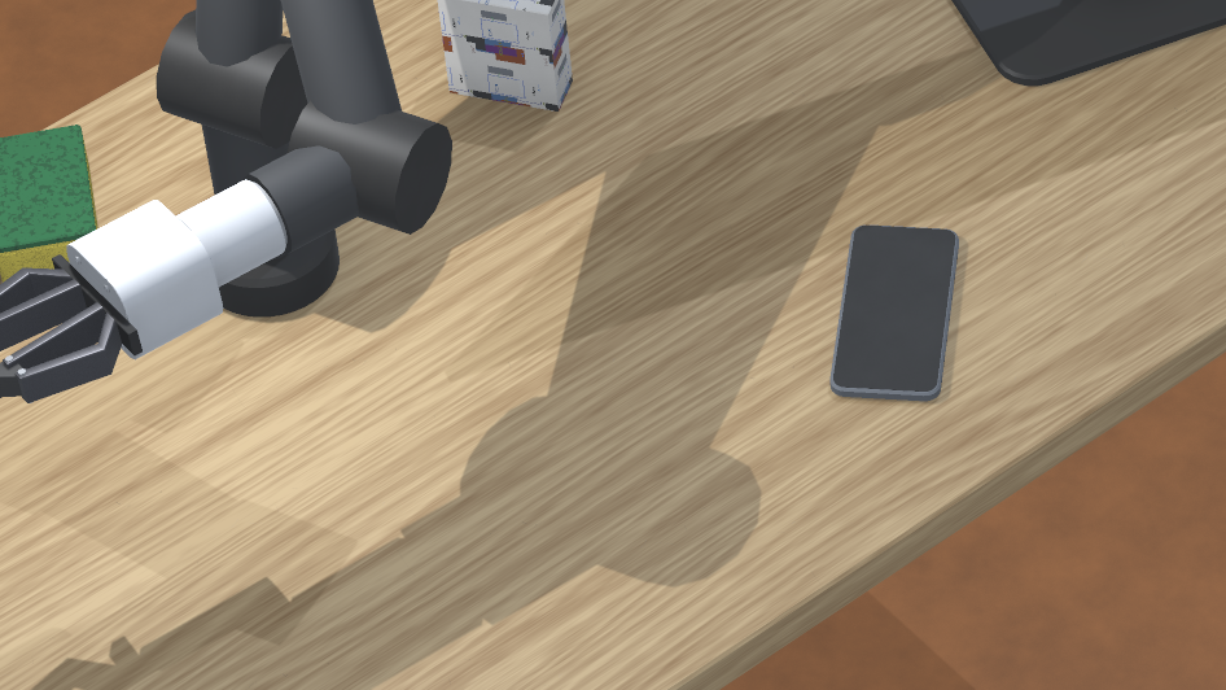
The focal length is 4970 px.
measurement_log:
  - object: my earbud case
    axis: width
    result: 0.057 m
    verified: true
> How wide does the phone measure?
approx. 0.07 m
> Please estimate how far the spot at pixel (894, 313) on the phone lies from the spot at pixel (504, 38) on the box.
approx. 0.32 m
